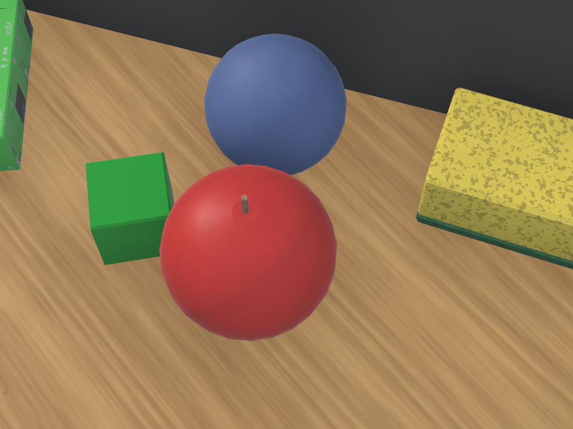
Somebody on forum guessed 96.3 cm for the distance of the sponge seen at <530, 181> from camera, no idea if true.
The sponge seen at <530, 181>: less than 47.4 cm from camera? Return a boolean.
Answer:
True
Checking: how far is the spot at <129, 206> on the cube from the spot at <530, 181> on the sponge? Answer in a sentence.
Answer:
Measured point to point, the spot at <129, 206> on the cube and the spot at <530, 181> on the sponge are 17.7 cm apart.
